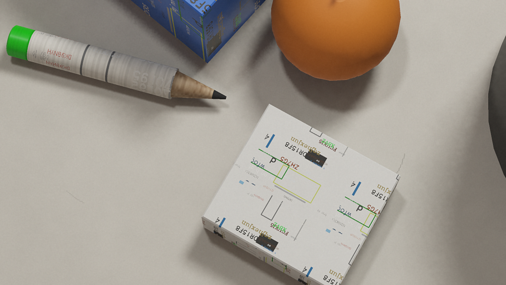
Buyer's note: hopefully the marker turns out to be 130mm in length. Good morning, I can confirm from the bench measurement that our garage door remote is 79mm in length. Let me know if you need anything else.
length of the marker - 134mm.
